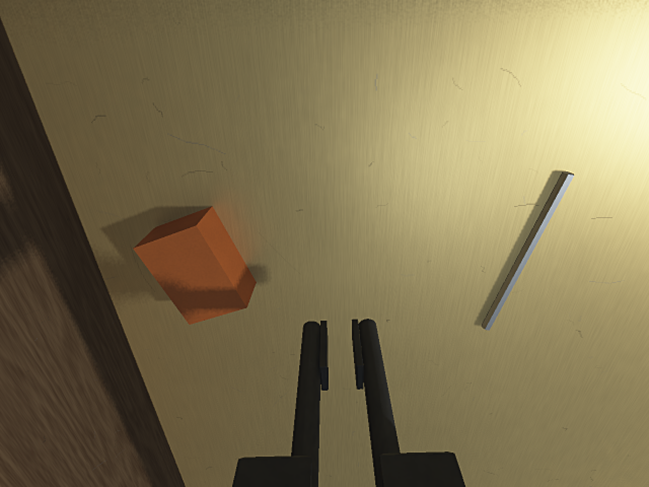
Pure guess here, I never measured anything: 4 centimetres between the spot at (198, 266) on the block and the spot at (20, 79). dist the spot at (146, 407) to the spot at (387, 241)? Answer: 39.2 centimetres.
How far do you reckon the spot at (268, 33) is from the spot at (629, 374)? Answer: 23.6 centimetres.
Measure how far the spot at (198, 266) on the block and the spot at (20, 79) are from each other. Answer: 22.9 centimetres.
